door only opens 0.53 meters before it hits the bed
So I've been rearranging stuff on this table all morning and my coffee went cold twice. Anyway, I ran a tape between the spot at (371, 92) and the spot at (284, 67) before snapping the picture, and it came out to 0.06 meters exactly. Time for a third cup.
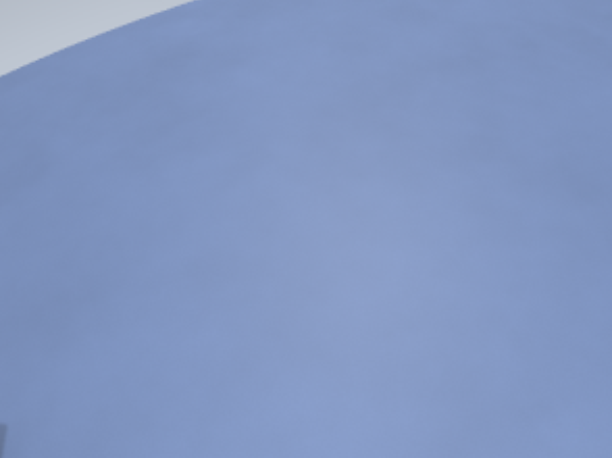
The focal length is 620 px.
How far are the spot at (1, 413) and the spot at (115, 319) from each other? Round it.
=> Roughly 0.06 meters.
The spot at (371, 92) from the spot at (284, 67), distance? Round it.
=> 0.06 meters.
